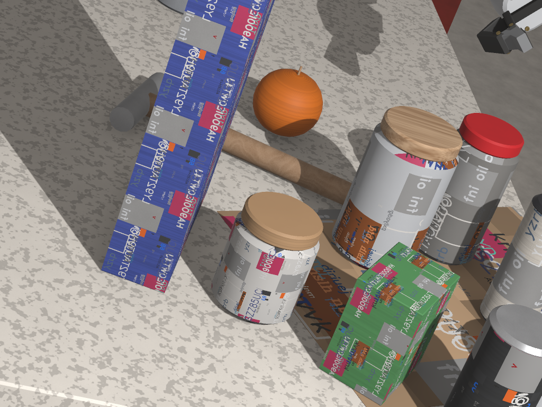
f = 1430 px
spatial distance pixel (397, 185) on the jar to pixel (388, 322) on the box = 20 centimetres.
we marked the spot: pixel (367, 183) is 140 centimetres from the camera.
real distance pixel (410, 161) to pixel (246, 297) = 22 centimetres.
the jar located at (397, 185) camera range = 138 centimetres.
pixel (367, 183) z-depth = 140 centimetres.
